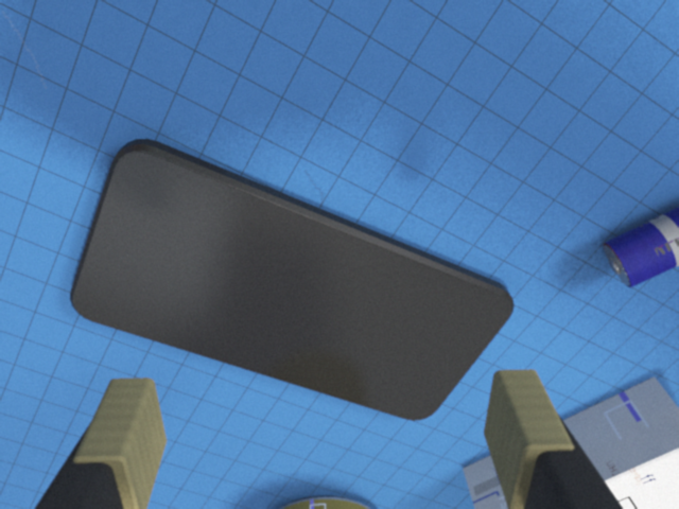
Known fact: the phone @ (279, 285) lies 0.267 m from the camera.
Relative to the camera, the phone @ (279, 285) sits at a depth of 0.267 m.
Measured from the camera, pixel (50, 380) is 0.301 m away.
